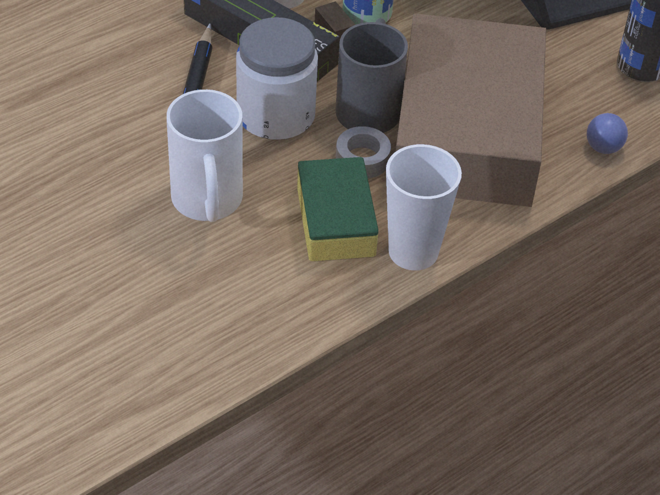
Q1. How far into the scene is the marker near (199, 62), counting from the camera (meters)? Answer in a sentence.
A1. The depth of the marker near (199, 62) is 1.49 meters.

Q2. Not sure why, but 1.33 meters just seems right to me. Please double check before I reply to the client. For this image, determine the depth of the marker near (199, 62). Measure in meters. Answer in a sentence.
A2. The marker near (199, 62) has a depth from the camera of 1.49 meters.

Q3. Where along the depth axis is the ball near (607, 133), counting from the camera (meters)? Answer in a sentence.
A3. The ball near (607, 133) has a depth from the camera of 1.43 meters.

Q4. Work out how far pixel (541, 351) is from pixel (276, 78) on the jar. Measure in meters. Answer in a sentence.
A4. Between pixel (276, 78) on the jar and pixel (541, 351), the distance is 0.89 meters.

